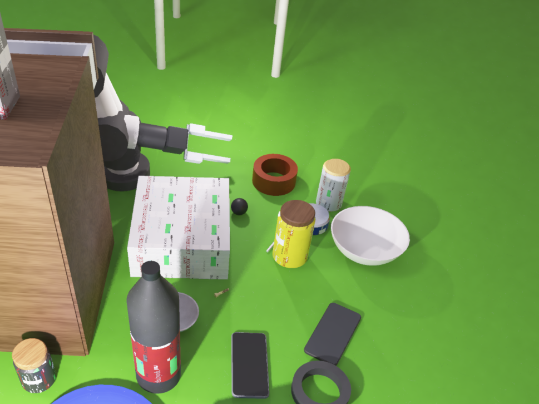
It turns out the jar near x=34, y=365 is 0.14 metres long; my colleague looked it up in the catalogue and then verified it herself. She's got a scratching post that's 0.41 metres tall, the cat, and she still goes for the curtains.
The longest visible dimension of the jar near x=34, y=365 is 0.14 metres.
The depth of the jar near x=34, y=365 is 1.39 metres.
